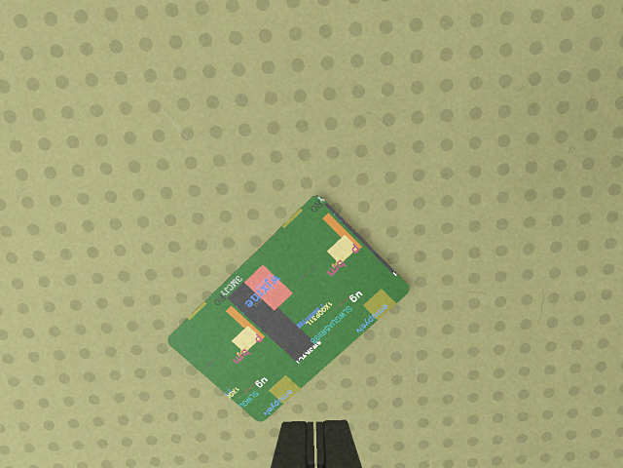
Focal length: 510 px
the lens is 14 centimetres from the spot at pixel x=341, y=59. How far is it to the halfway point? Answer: That comes to 7 centimetres.
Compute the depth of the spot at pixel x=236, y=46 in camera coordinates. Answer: 14 centimetres from the camera.
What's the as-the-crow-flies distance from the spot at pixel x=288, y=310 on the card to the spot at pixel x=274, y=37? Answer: 8 centimetres
